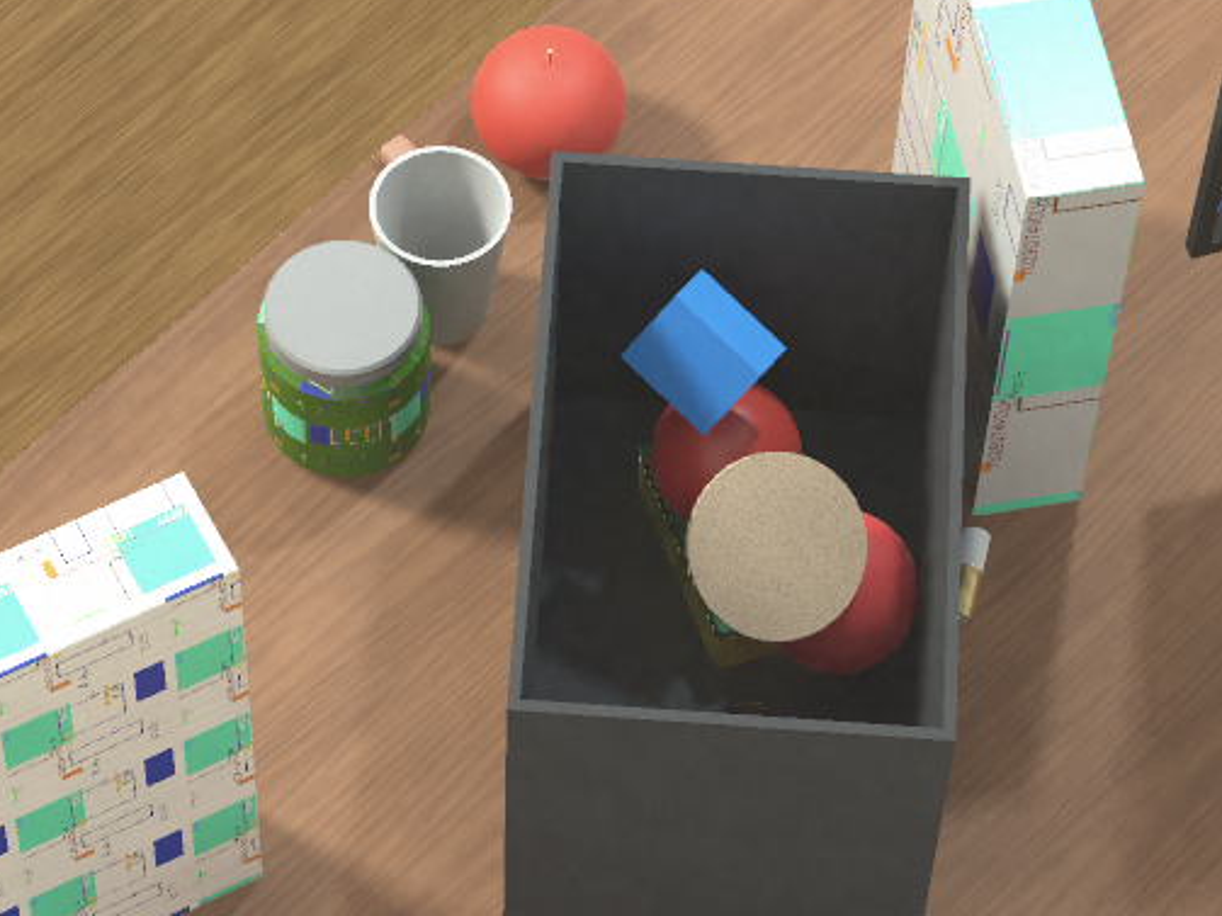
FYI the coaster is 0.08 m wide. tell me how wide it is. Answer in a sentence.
No need to estimate: it's 0.08 m.
